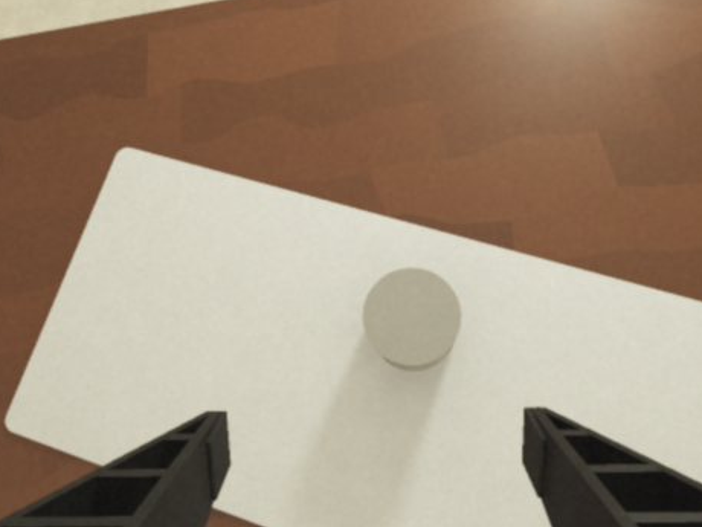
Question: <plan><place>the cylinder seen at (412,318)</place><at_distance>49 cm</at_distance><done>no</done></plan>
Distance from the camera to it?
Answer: About 37.3 cm

